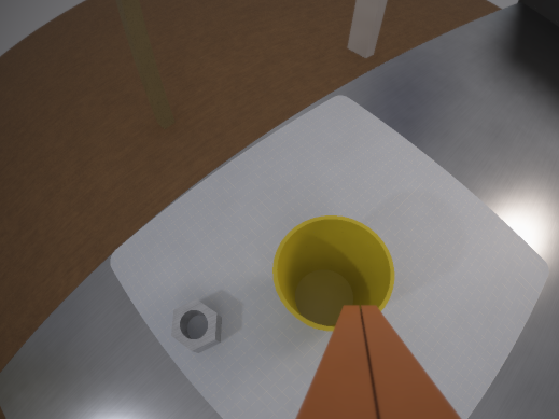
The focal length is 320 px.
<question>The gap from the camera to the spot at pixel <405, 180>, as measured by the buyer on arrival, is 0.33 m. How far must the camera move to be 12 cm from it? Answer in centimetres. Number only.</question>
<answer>21</answer>
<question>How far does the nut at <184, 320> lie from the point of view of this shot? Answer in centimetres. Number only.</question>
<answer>25.2</answer>
